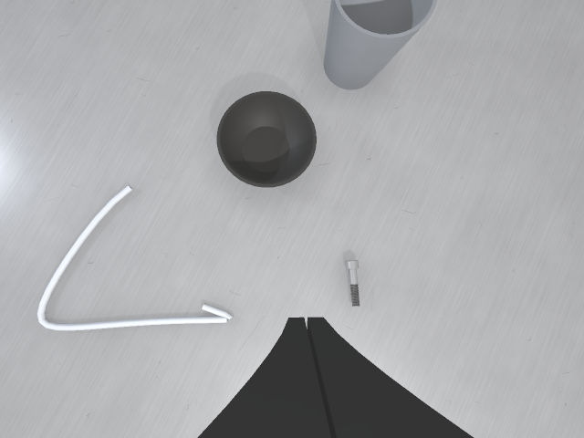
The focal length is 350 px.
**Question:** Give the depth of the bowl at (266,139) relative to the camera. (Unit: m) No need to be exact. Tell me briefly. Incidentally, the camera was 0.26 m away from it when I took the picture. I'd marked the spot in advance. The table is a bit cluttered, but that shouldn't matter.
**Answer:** Based on your figure, 0.26 m.

